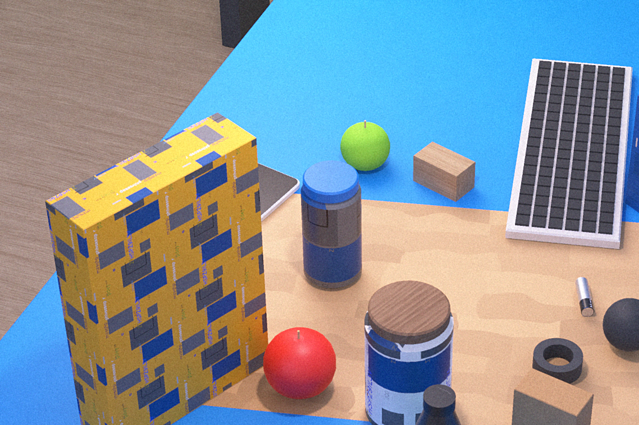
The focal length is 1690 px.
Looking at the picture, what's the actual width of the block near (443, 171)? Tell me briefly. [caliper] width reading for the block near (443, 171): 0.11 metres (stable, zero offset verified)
0.11 metres
